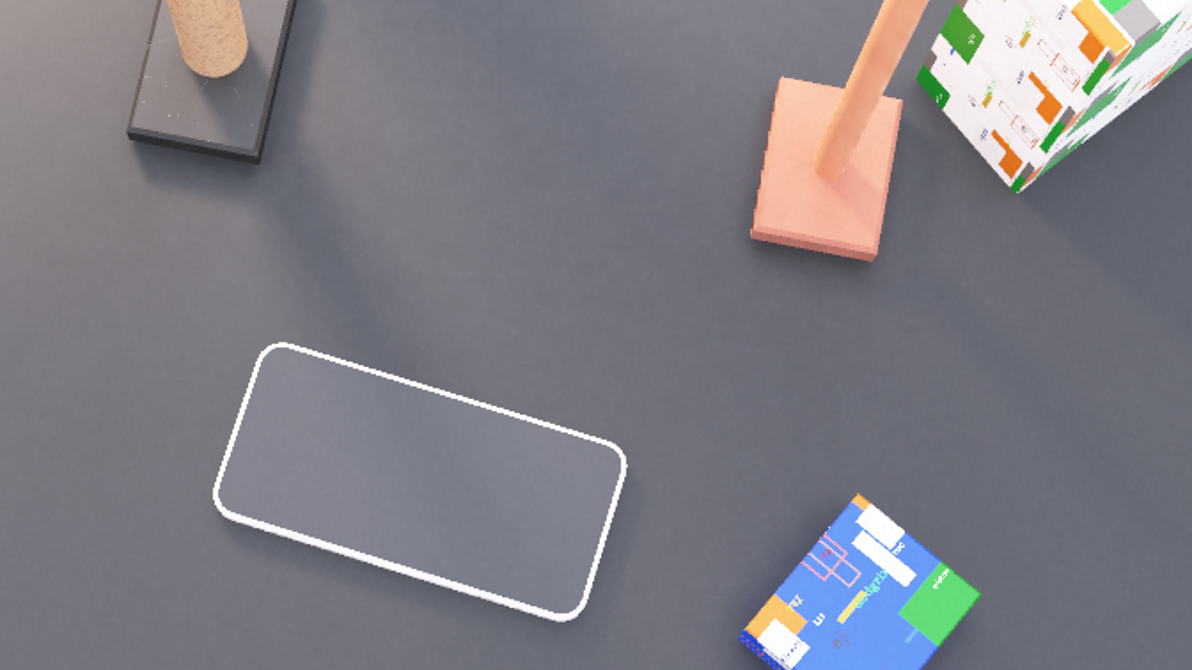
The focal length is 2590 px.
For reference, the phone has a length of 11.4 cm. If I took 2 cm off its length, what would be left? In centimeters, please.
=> 9.4 cm
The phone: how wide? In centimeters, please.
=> 5.5 cm
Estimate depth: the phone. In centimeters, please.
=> 76.4 cm
